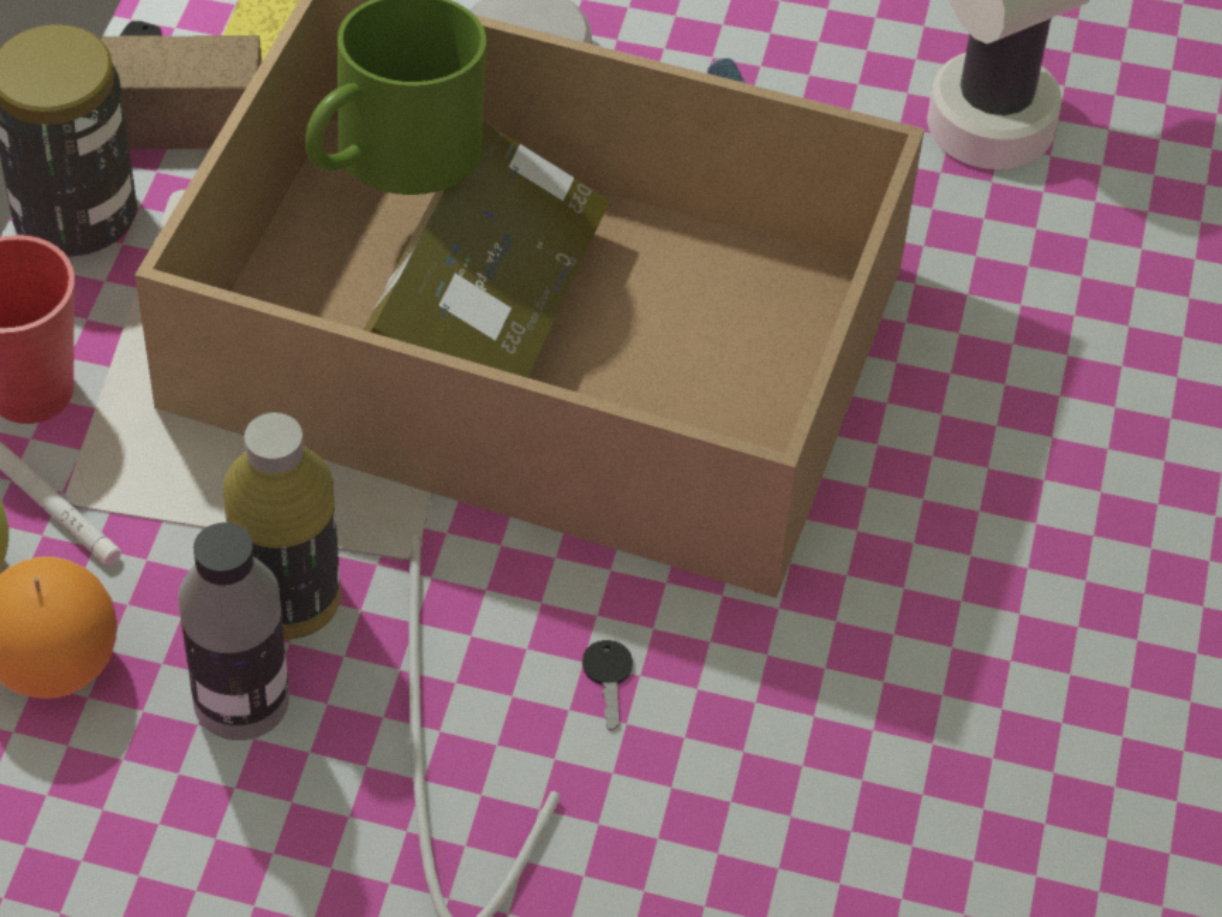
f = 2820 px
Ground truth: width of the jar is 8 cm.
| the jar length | 15 cm |
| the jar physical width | 8 cm |
